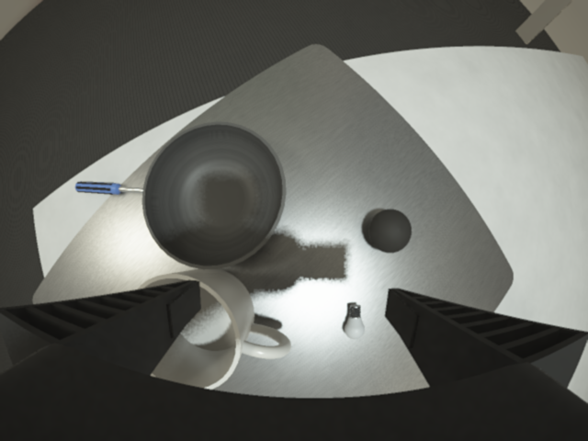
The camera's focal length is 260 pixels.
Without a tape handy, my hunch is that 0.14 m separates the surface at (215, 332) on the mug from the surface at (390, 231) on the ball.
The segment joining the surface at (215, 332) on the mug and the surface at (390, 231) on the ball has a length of 0.194 m.
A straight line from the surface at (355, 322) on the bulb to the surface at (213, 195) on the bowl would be 0.188 m long.
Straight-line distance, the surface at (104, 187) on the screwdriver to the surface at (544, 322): 0.659 m.
